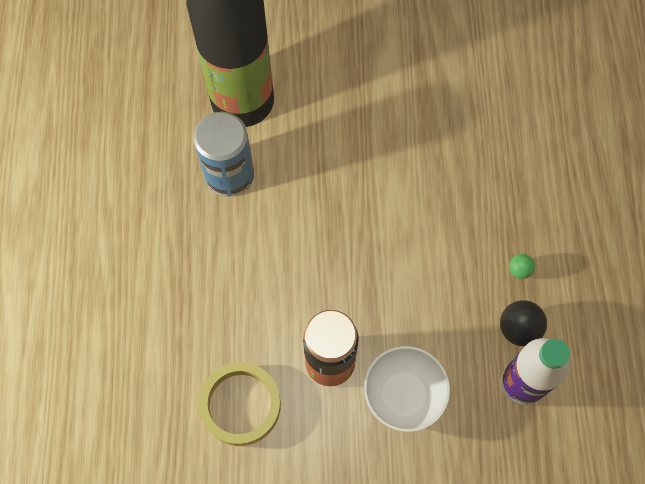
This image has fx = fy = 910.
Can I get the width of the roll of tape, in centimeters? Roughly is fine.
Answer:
10 cm.
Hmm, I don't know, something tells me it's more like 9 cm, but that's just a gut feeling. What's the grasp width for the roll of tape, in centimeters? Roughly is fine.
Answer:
10 cm.
